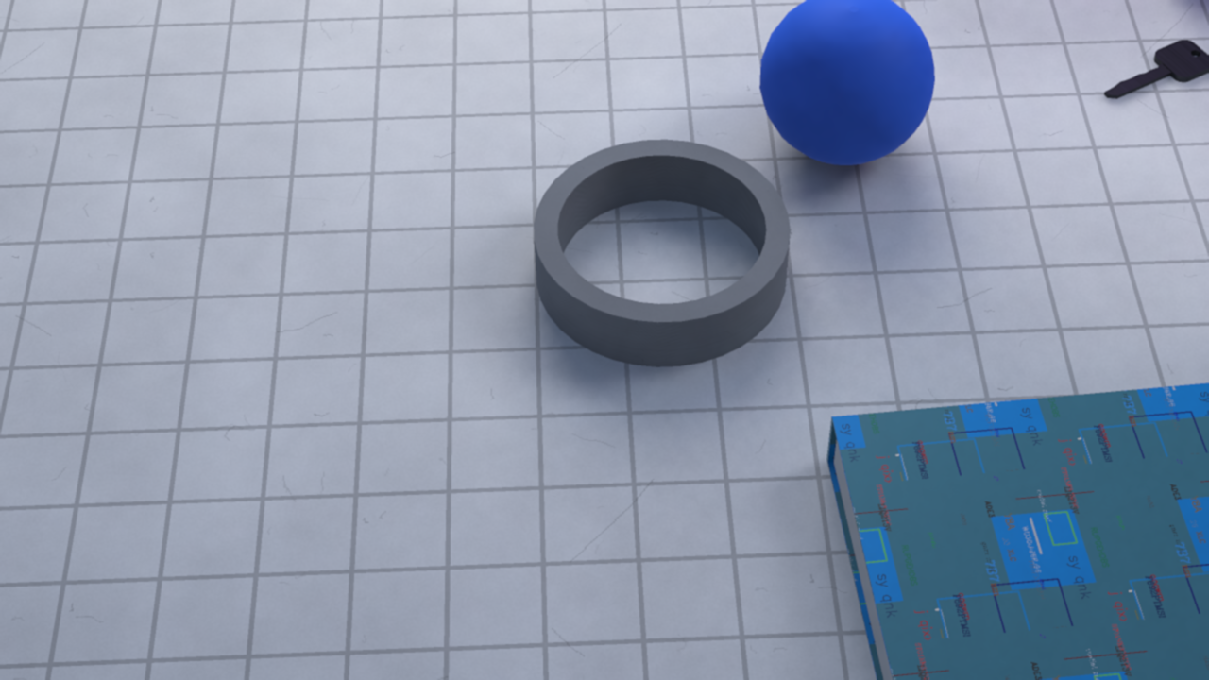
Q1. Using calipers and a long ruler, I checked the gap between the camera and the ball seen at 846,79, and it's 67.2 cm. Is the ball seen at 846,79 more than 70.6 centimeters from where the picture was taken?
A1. nope

